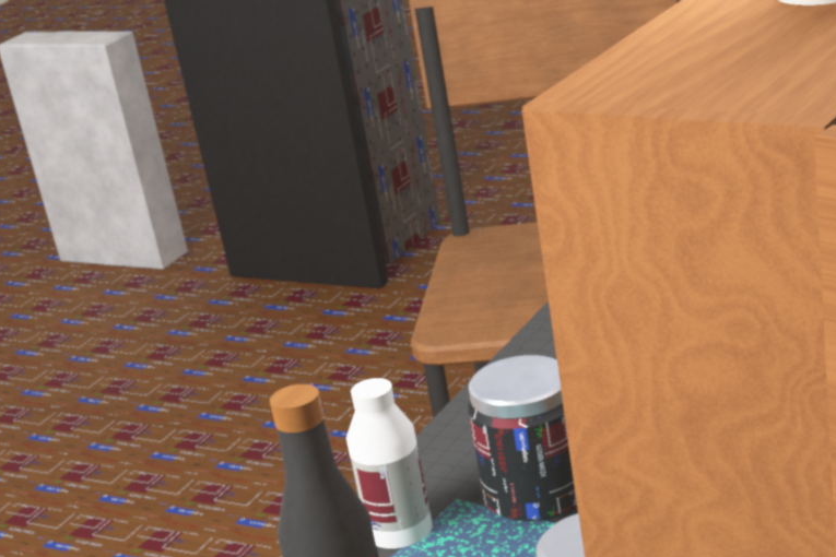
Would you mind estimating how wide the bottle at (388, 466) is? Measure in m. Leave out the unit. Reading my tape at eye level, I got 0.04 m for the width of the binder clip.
0.05
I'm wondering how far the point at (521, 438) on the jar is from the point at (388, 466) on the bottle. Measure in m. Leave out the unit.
0.1
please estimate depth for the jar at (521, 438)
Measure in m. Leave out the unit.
1.21
